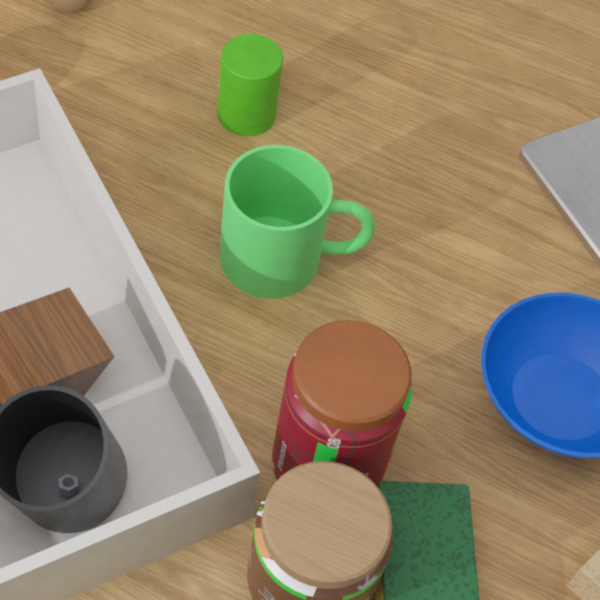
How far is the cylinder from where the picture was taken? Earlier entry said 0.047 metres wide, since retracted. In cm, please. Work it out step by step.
Real size ≈ 4.8 cm
Edge pixels: (219, 81), (278, 88)
Size in the image = √((278 - 219)² + (88 - 81)²) = 59 px
Focal length ≈ 1270 px
Depth = focal length × real size / size in the image = 1270 × 4.8 / 59 = 103.3 cm
